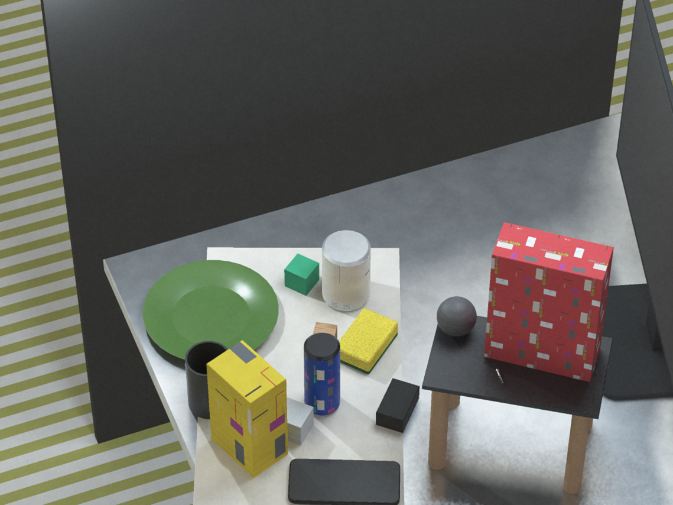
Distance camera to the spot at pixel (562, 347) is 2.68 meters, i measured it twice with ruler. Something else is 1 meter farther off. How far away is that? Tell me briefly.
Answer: That comes to 3.68 meters.
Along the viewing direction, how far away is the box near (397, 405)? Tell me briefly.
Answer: It's 2.86 meters away.
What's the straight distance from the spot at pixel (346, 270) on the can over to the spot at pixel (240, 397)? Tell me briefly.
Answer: Straight line: 0.29 meters.
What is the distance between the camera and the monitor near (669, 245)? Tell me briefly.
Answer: That's 2.75 meters.
